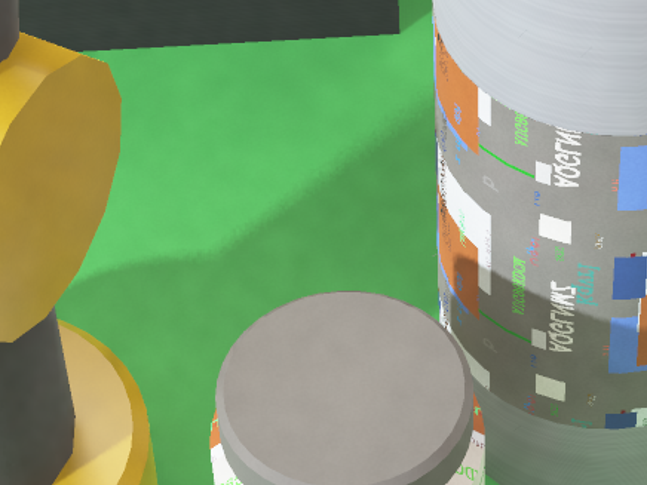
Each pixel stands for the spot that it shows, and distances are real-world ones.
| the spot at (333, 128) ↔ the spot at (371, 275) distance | 5.8 cm |
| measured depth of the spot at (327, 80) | 89.4 cm |
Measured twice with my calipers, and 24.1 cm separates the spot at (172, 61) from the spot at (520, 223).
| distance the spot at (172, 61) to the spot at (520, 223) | 24.1 cm |
